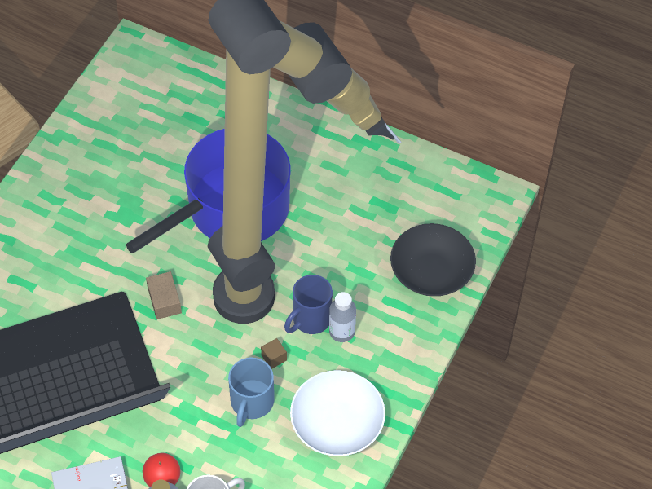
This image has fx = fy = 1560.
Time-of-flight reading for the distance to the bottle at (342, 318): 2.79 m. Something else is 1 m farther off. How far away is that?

3.79 m.

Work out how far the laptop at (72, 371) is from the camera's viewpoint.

2.81 m.

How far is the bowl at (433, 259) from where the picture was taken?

2.95 m.

